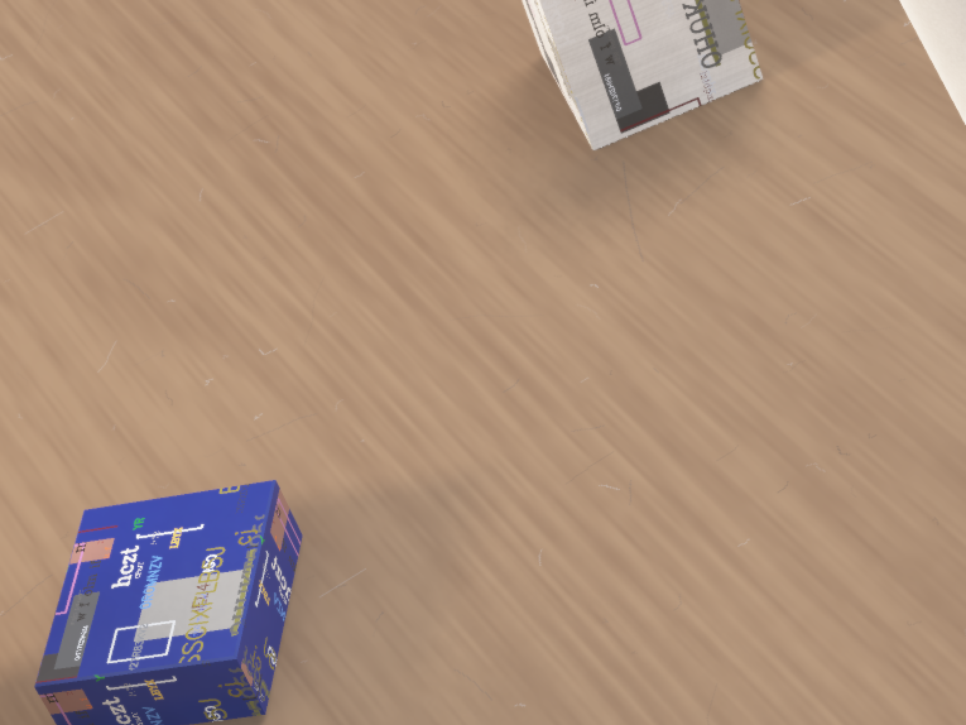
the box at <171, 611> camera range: 0.97 meters
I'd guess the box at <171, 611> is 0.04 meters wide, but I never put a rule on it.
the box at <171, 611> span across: 0.08 meters
